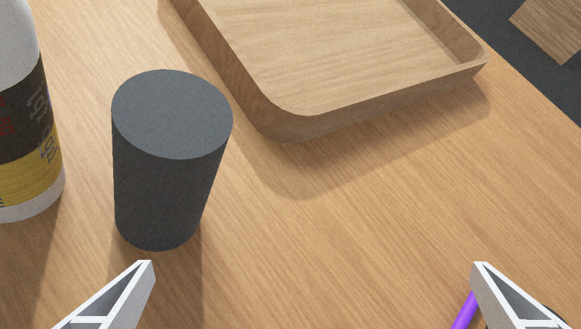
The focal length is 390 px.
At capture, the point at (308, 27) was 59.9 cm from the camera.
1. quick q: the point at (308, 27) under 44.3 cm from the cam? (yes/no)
no
